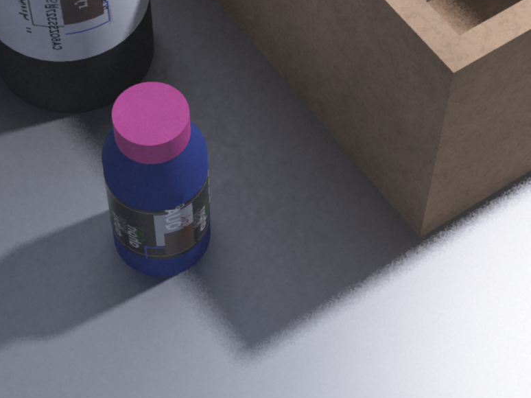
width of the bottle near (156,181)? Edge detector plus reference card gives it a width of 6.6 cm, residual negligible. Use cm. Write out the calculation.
True size = 6.6 cm (as stated)
So the width is 6.6 cm.
